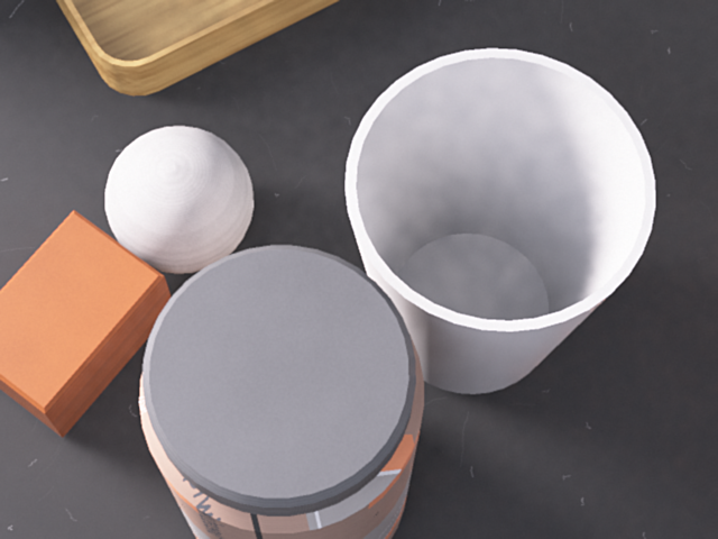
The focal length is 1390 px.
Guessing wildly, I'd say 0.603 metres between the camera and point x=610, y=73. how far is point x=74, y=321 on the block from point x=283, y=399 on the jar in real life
0.137 metres
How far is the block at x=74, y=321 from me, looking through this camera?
0.471 metres
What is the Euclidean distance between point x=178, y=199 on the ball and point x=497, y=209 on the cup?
0.114 metres
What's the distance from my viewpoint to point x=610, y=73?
0.547 metres
